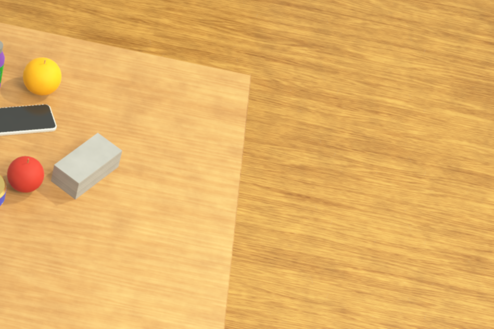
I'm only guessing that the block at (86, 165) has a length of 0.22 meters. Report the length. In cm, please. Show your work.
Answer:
Depth ≈ 326.4 cm
Opposite edges: (59, 186), (113, 144)
Size in pixels = √((113 − 59)² + (186 − 144)²) = 68 px
Focal length ≈ 1690 px
Real size = depth × size in pixels / focal length = 326.4 × 68 / 1690 = 13.1 cm
